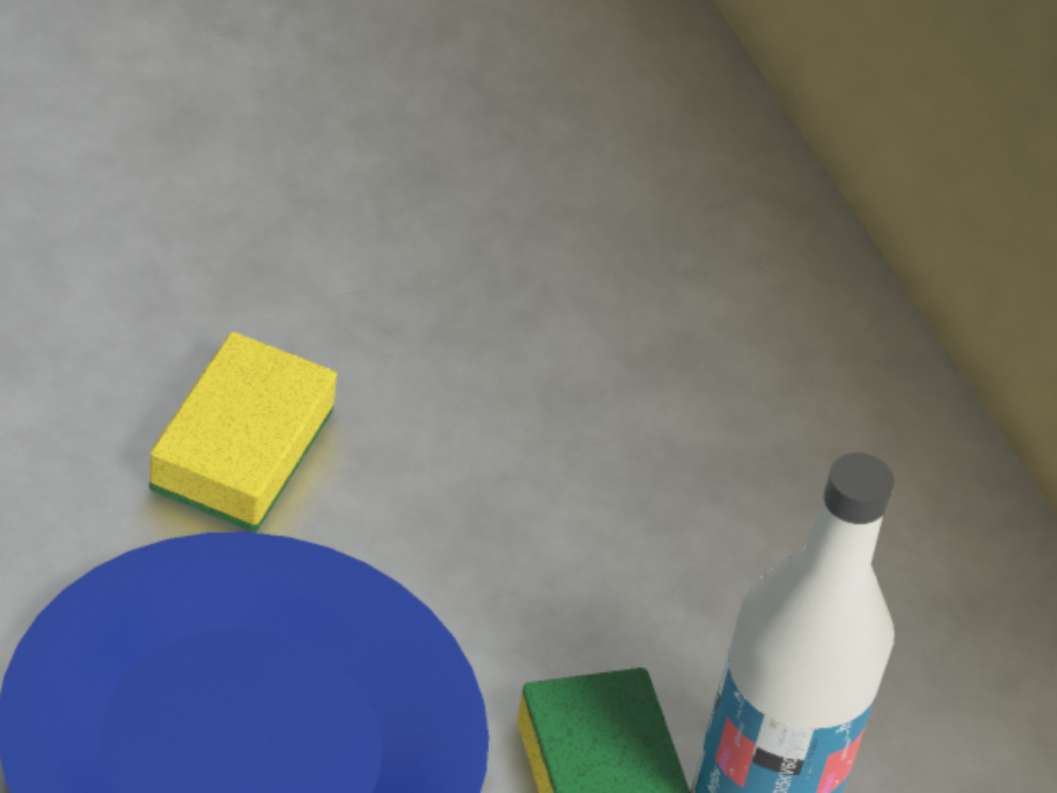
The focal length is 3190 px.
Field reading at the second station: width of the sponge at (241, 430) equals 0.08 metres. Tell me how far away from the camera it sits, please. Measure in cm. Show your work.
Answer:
Real size = 8.0 cm (given)
Endpoints: (188, 396), (297, 465)
Size in the image = √((297 - 188)² + (465 - 396)²) = 129 px
Depth = focal length × real size / size in the image = 3190 × 8.0 / 129 = 197.8 cm
